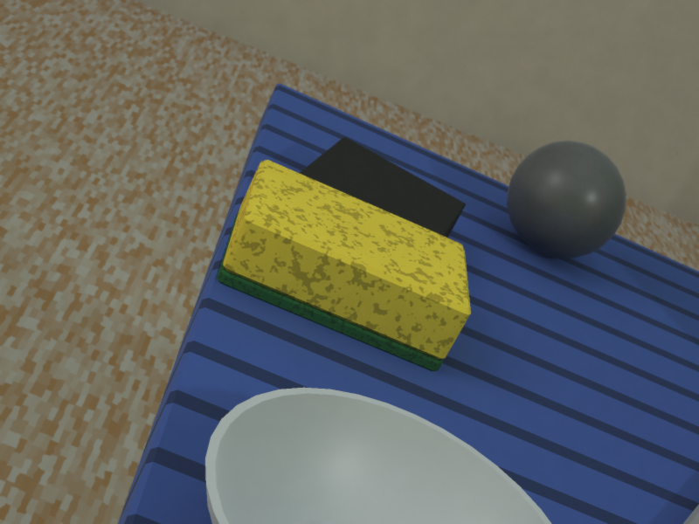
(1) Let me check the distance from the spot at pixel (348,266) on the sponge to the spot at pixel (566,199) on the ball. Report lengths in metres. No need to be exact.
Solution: 0.2 m
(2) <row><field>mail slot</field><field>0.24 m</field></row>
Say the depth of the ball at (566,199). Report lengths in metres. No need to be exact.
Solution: 0.66 m
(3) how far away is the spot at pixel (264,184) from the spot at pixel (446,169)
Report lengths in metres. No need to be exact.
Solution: 0.24 m
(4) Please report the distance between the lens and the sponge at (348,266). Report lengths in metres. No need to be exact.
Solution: 0.5 m
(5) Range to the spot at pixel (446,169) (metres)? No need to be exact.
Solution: 0.75 m
